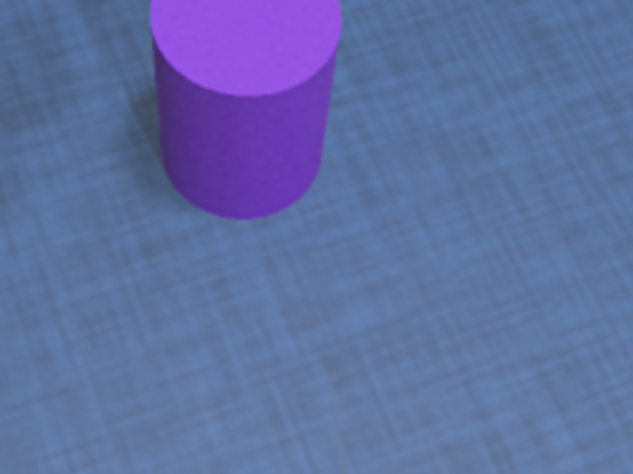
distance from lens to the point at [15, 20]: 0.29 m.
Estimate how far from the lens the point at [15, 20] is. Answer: 0.29 m
